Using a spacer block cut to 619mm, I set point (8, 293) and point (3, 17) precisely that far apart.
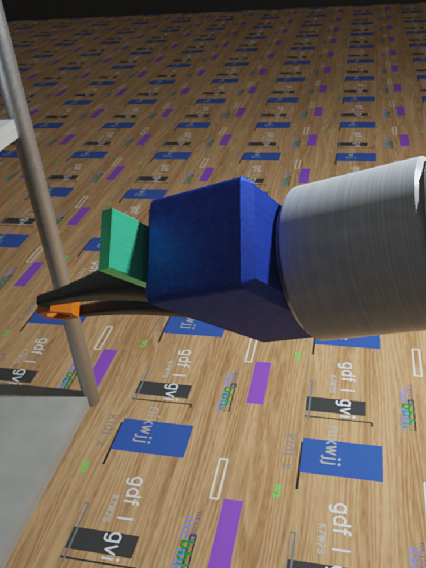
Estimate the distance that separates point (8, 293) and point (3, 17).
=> 619mm.
